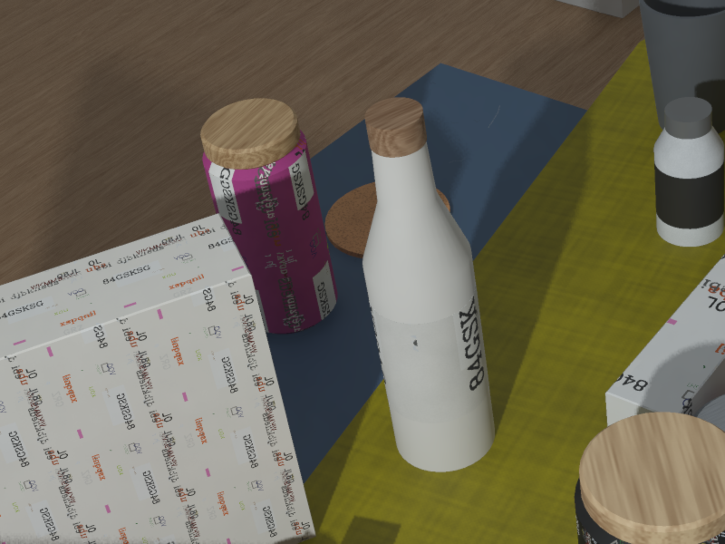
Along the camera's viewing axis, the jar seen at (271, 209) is 938 mm out.
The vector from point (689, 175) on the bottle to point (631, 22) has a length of 1794 mm.
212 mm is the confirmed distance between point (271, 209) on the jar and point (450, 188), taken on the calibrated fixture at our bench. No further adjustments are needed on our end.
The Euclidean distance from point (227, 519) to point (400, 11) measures 2136 mm.
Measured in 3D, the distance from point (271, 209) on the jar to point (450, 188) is 212 mm.
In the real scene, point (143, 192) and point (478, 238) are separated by 1524 mm, point to point.
